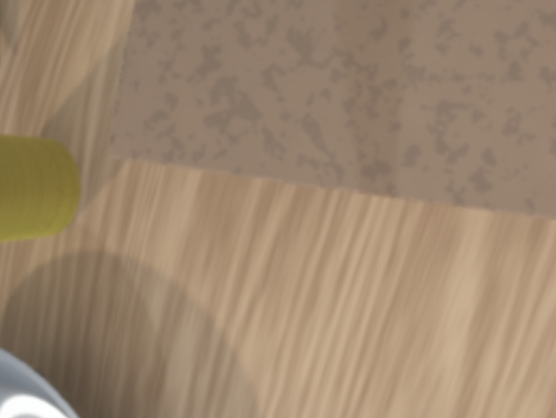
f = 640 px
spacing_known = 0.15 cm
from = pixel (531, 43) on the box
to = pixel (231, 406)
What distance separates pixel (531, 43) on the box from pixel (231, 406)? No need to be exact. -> I think there's been a mix-up: it looks like 0.15 m, not 0.15 cm.
